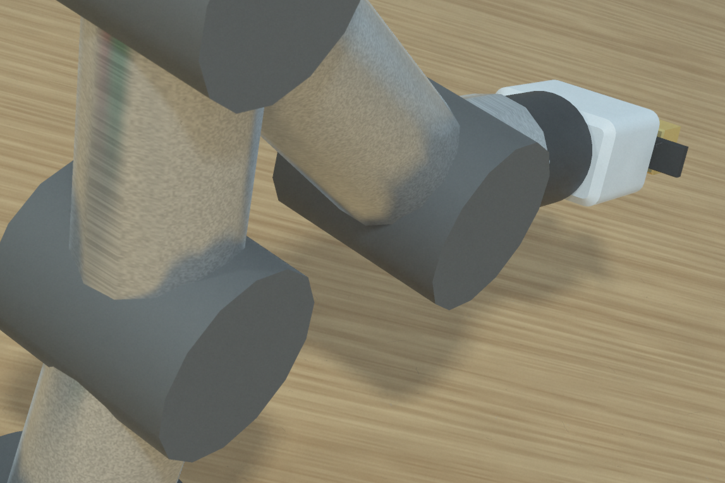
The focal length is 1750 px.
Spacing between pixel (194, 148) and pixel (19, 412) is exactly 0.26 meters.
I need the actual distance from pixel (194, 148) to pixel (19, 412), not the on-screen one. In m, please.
0.26m.
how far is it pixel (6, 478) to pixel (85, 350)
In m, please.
0.096m.
